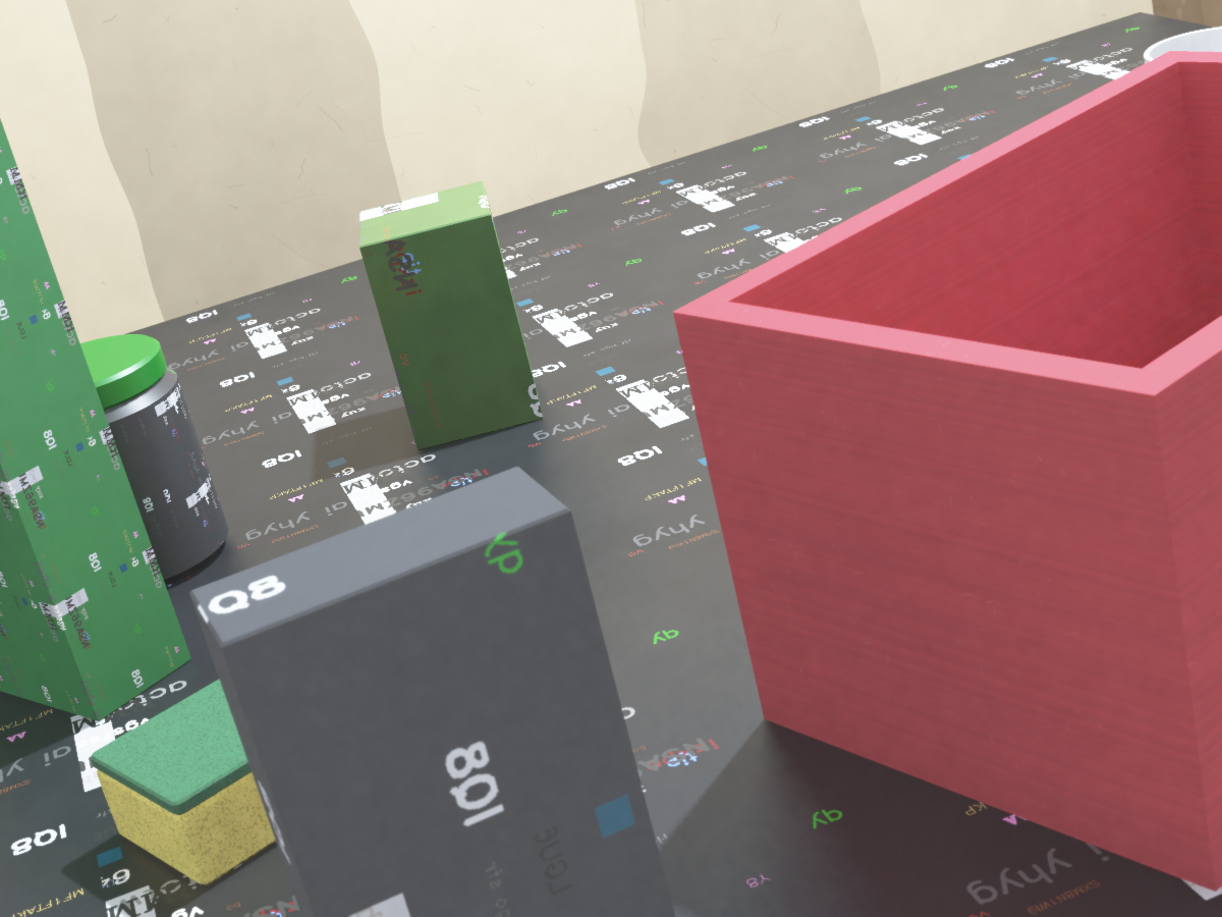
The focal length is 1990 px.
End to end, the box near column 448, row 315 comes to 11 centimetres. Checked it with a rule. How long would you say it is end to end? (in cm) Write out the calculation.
Actual size ≈ 11.0 cm, as given
No estimate is needed, so the answer is 11.0 cm.
